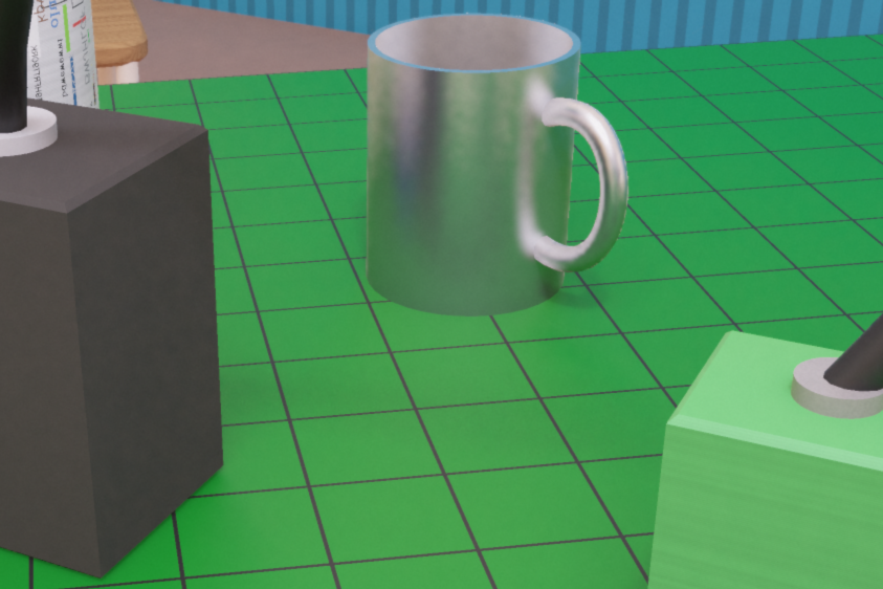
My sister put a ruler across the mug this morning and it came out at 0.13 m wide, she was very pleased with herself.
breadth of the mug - 0.13 m
